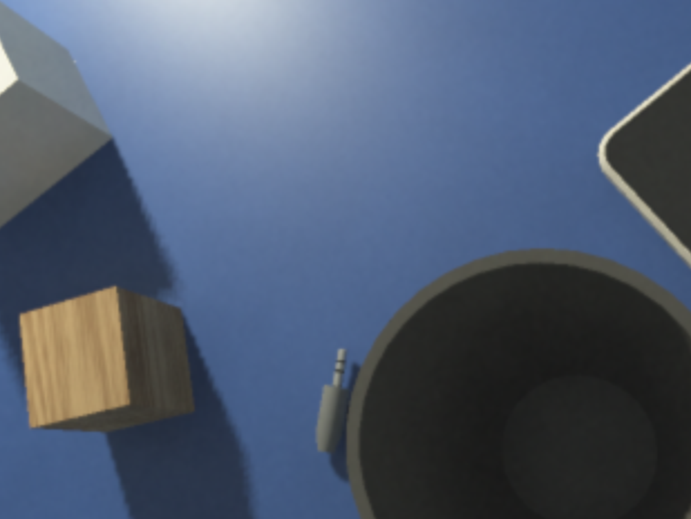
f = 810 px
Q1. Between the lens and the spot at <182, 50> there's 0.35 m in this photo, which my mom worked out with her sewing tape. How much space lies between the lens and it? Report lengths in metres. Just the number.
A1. 0.35

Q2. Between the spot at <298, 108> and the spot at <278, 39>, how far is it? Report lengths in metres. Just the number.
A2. 0.032

